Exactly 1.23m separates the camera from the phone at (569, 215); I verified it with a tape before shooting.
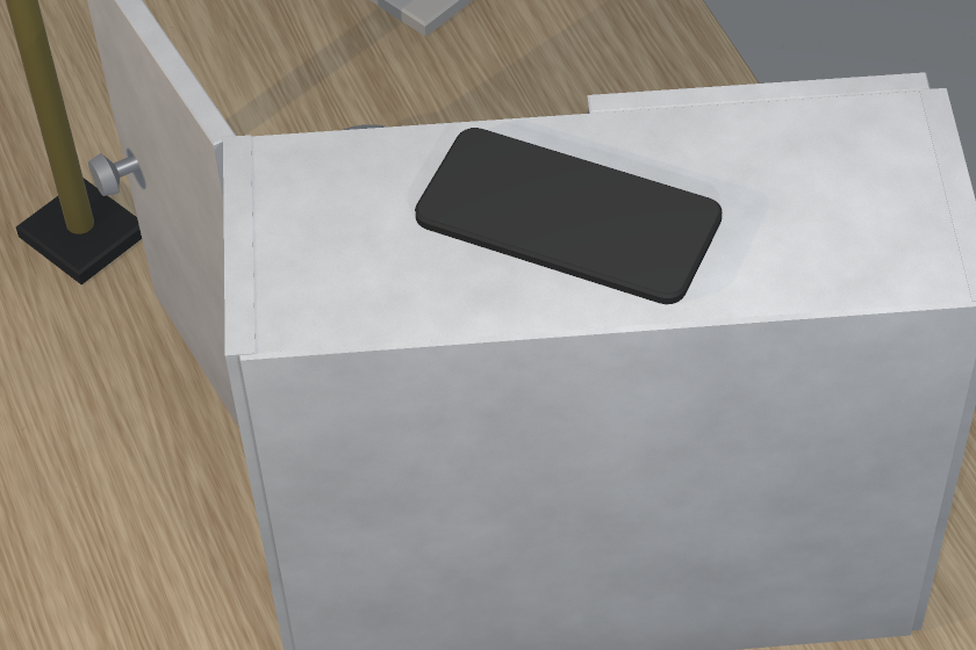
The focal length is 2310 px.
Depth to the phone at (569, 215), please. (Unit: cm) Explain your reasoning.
Depth ≈ 123.0 cm (your figure)
There's nothing to calculate: the depth is 123.0 cm.
